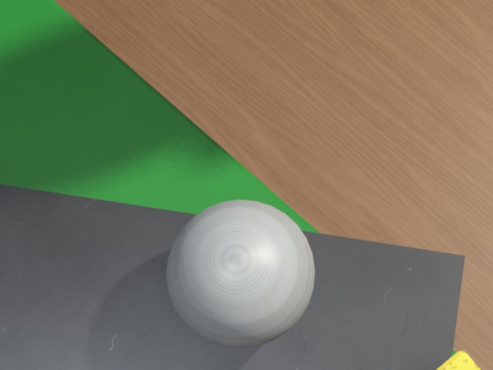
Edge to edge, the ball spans 65mm.
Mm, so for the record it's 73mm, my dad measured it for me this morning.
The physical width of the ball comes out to 73mm.
